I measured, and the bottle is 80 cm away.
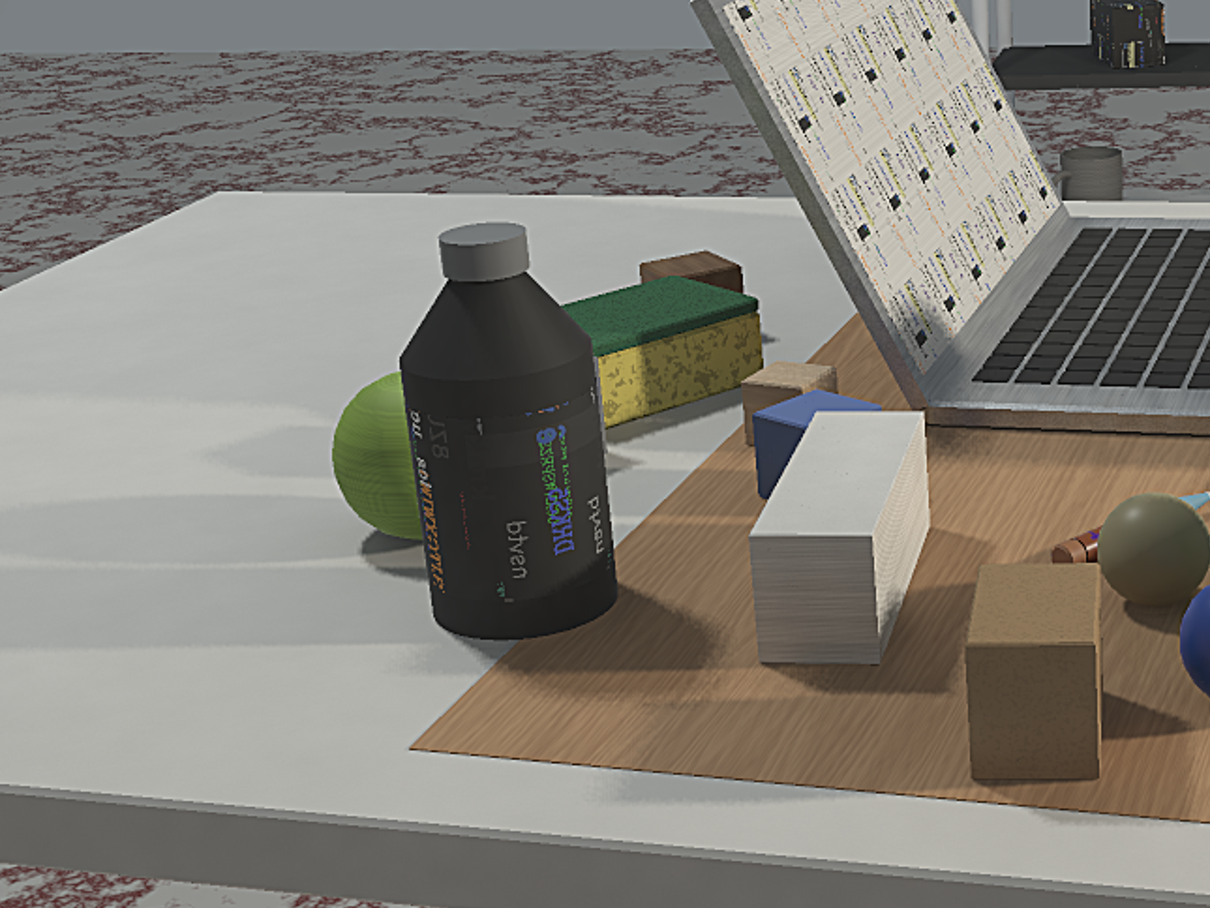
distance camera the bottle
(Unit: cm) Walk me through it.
Depth = 80.0 cm, as given
Answer: 80.0 cm
